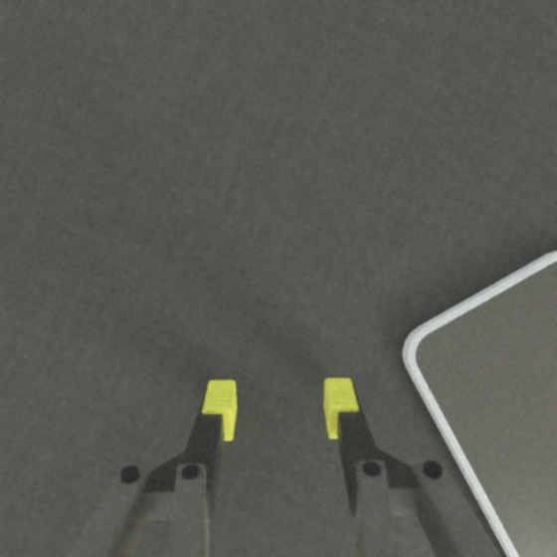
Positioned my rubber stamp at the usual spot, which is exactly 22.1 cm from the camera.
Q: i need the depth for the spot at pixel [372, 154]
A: 16.7 cm
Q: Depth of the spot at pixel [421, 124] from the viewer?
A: 16.8 cm
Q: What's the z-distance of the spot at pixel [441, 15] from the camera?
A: 17 cm
